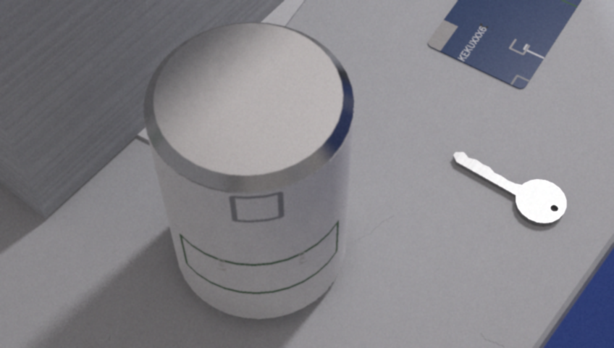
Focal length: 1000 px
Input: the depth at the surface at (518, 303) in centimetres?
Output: 42.5 cm
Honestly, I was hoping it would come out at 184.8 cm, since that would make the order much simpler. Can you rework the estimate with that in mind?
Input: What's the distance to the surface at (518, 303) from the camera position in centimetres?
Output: 42.5 cm
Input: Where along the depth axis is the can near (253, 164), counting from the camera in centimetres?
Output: 33.2 cm
